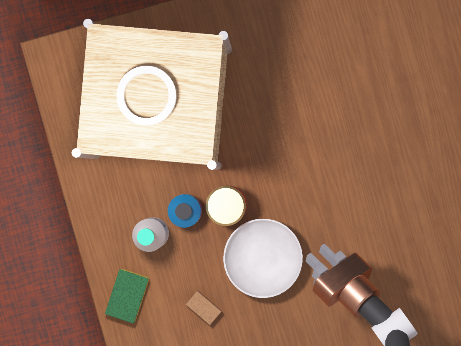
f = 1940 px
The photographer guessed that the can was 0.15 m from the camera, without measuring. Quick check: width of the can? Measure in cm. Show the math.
Distance ≈ 356.5 cm
Edges: (205, 205), (246, 205)
Size in the image = 246 - 205 = 41 px
True size = distance × size in the image / focal length = 356.5 × 41 / 1940 = 7.5 cm
